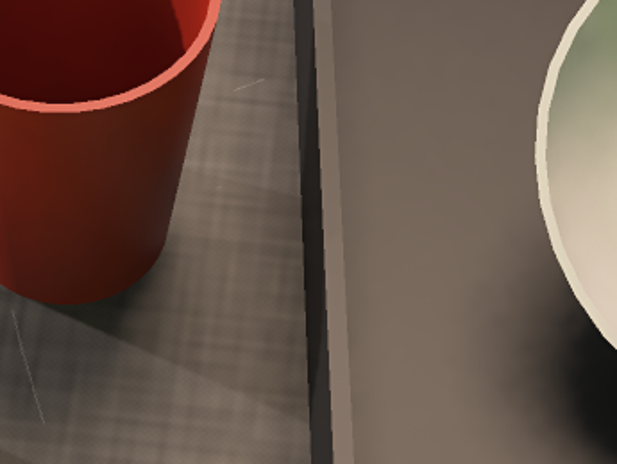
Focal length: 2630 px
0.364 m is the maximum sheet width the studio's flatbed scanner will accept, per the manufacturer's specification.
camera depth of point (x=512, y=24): 0.863 m
